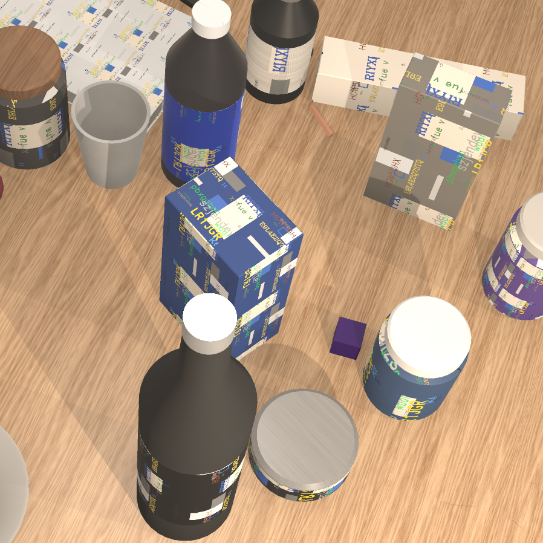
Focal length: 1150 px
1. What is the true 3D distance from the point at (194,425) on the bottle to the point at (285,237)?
18.4 centimetres
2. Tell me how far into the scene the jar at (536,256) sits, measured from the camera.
92 centimetres
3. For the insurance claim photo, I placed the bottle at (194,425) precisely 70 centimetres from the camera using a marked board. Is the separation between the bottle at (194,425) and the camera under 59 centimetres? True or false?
false
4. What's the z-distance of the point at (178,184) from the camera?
103 centimetres
